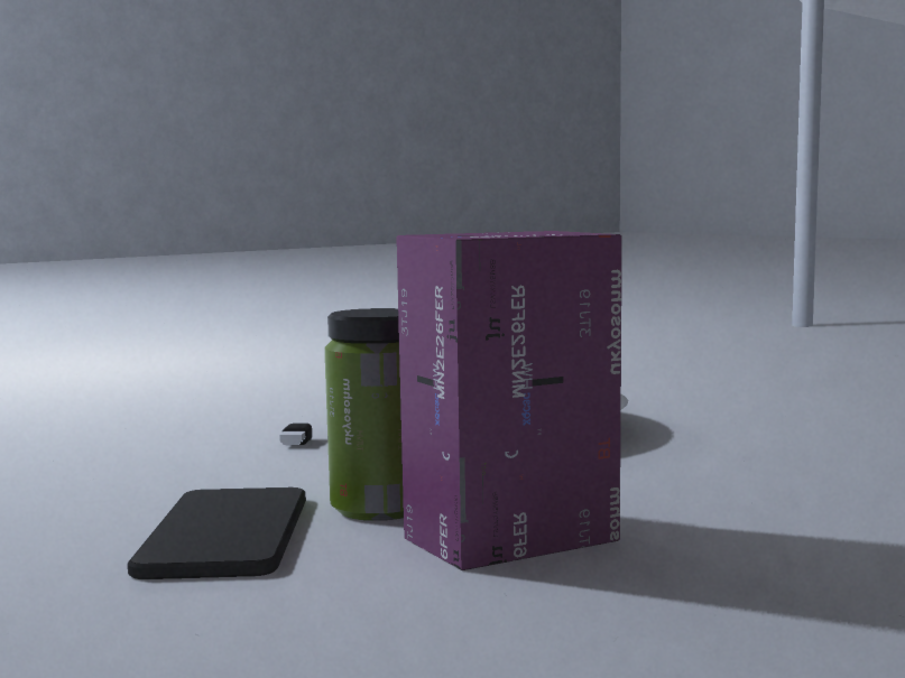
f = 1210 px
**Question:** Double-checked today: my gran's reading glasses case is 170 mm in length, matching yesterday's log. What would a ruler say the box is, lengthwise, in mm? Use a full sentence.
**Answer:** The overall length of the box works out to 169 mm.

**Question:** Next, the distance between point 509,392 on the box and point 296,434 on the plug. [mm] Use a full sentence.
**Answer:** Measured point to point, point 509,392 on the box and point 296,434 on the plug are 336 mm apart.

